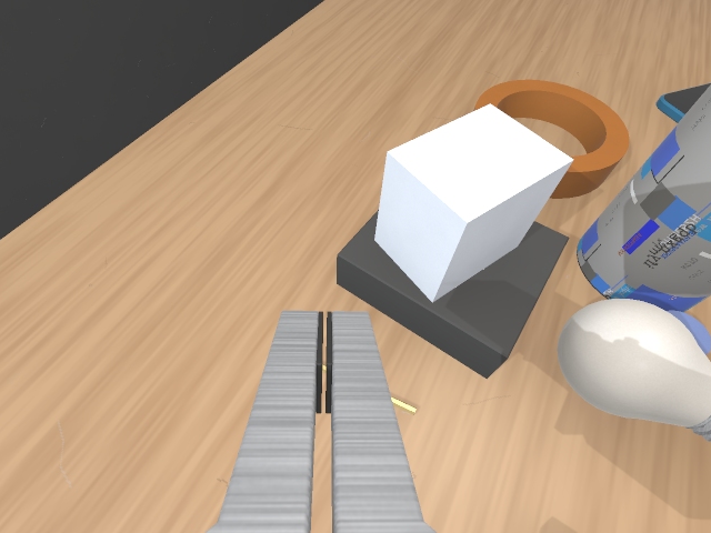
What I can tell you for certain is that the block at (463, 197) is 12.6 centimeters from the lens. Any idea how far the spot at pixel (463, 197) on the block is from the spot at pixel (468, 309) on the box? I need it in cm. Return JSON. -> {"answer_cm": 5.4}
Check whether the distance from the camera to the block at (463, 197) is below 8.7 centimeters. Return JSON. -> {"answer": false}
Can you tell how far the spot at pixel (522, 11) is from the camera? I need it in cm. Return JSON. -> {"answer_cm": 37.3}
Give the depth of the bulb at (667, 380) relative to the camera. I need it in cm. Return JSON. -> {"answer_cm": 13.4}
